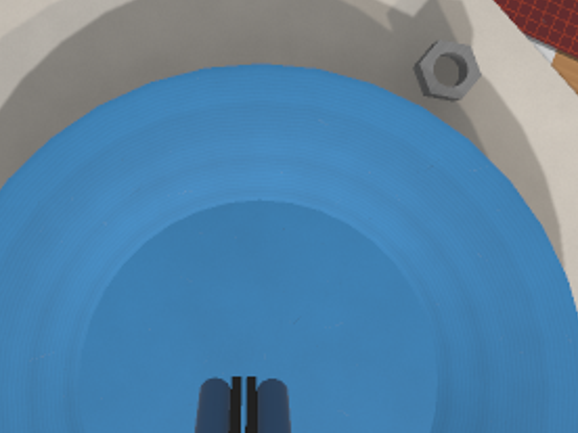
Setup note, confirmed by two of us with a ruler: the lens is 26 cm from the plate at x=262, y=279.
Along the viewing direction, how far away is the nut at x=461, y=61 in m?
approximately 0.257 m
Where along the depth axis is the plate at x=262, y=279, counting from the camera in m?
0.26 m
